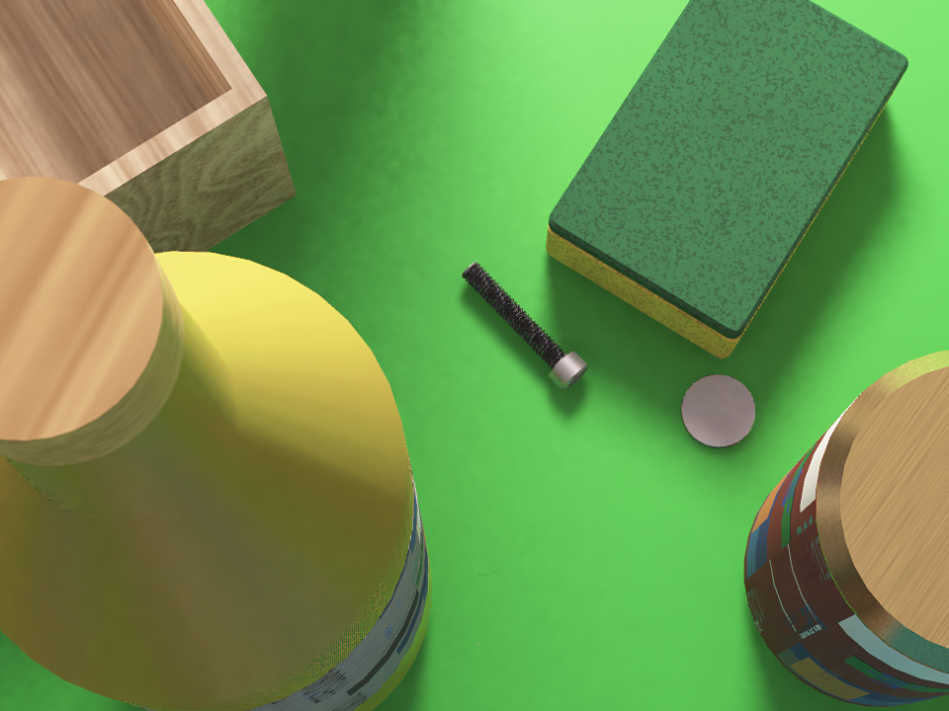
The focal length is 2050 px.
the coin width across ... 1.9 centimetres
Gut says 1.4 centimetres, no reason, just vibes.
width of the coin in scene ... 1.9 centimetres
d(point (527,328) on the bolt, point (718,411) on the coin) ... 5.4 centimetres
